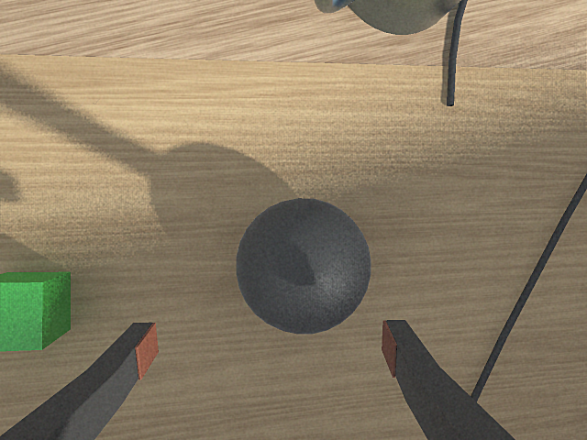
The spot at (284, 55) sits 223 millimeters from the camera.
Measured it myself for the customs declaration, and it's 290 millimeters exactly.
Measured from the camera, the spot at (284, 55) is 290 millimeters away.
